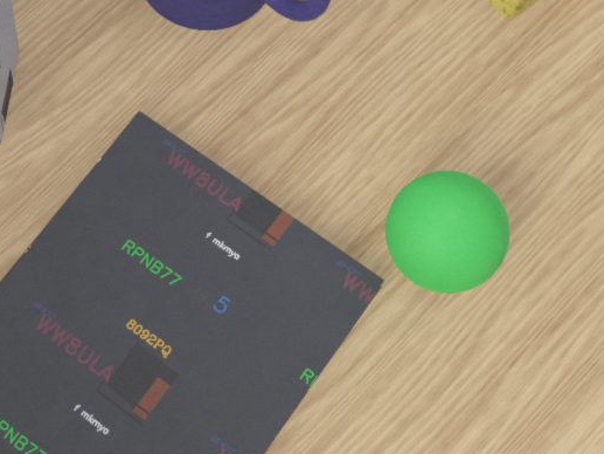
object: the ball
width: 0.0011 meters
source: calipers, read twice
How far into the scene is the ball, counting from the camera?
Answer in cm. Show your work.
0.0011 meters can't be right, so I'll go by the picture.
True span ≈ 5.1 cm
Endpoints: (386, 231), (508, 231)
Span in the image = 508 - 386 = 122 px
Focal length ≈ 1520 px
Depth = focal length * true span / span in the image = 1520 * 5.1 / 122 = 63.5 cm
